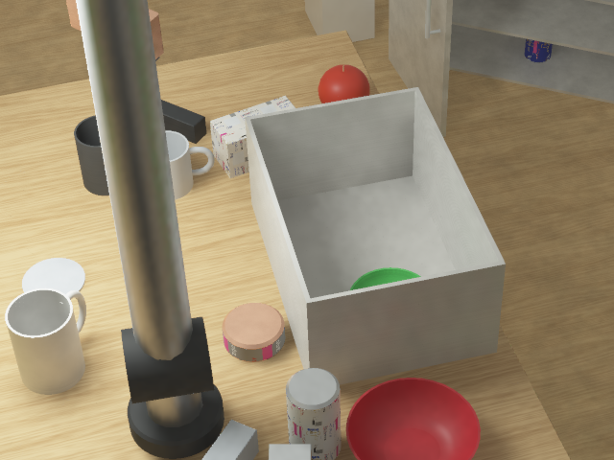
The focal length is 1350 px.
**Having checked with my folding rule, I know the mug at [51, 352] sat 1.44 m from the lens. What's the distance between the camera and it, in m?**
1.44m.

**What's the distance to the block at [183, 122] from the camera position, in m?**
1.77m.

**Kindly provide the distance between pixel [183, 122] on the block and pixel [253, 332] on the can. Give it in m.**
0.38m.

